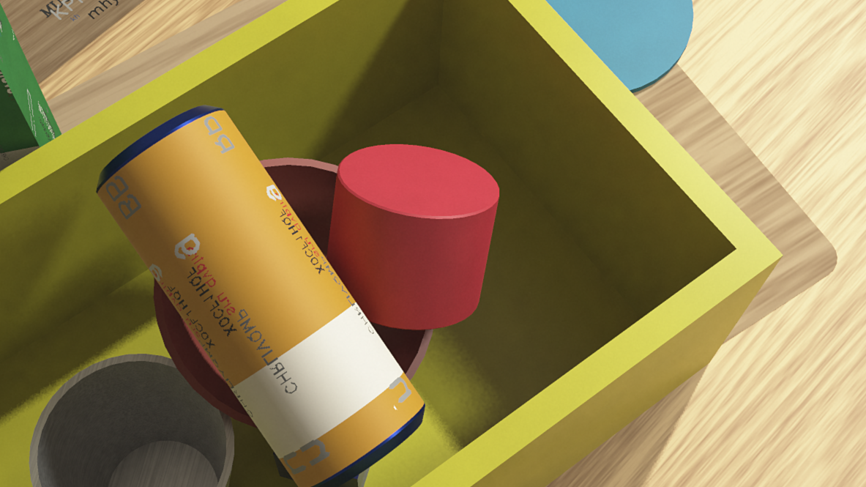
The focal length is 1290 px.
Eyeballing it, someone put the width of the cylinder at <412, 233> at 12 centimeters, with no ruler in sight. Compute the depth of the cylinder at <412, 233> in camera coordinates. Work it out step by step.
Real size ≈ 5.7 cm
Endpoints: (331, 225), (488, 249)
Apparent size = √((488 - 331)² + (249 - 225)²) = 159 px
Distance = focal length · real size / apparent size = 1290 · 5.7 / 159 = 46.2 cm
